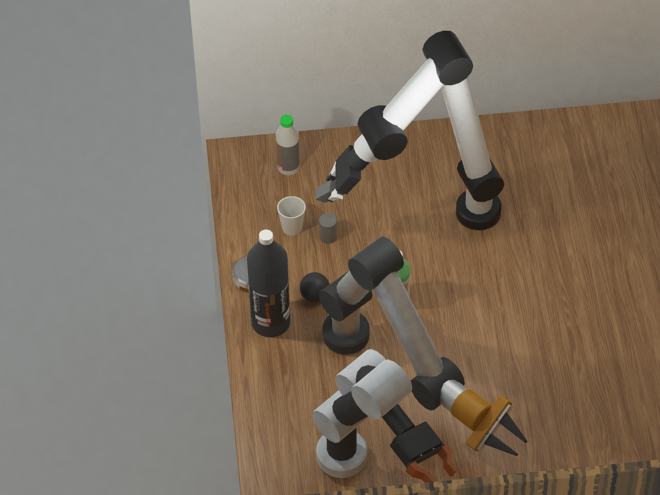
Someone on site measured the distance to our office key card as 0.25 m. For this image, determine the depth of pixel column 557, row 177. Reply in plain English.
Maybe 5.31 m.

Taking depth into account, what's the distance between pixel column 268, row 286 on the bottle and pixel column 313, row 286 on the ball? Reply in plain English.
My estimate is 0.18 m.

